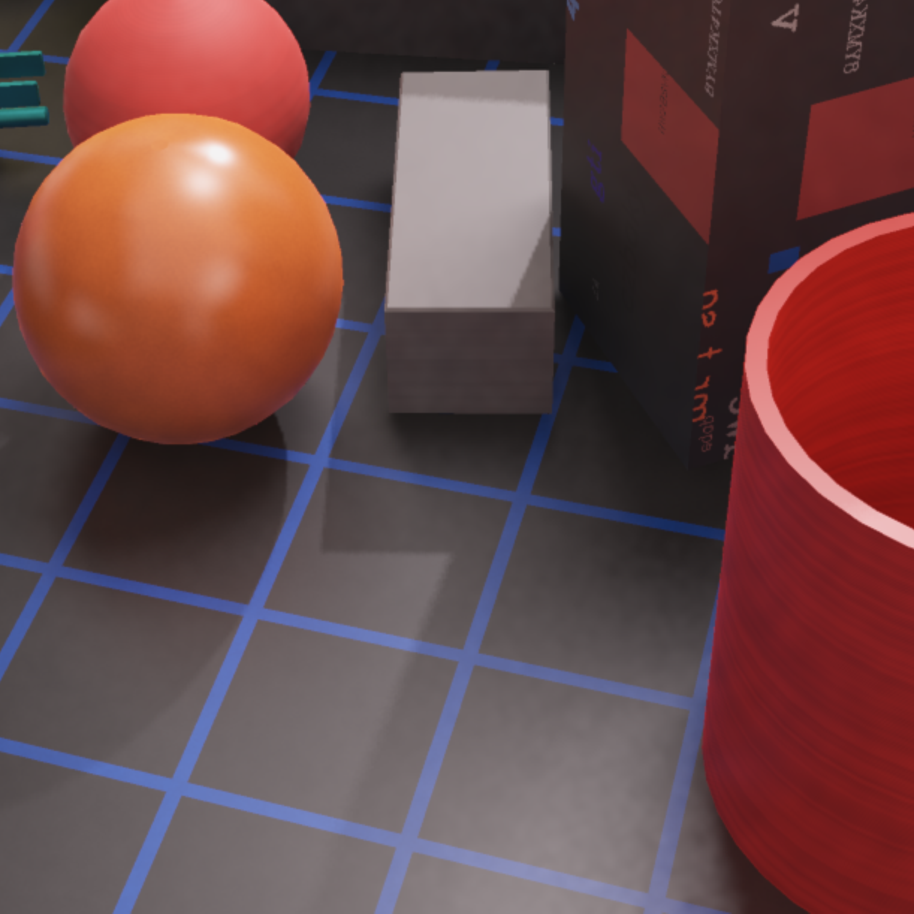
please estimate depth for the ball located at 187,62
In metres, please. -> 0.436
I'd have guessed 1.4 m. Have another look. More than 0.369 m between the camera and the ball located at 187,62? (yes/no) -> Yes.
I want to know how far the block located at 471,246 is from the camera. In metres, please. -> 0.414
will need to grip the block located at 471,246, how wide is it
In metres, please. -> 0.033
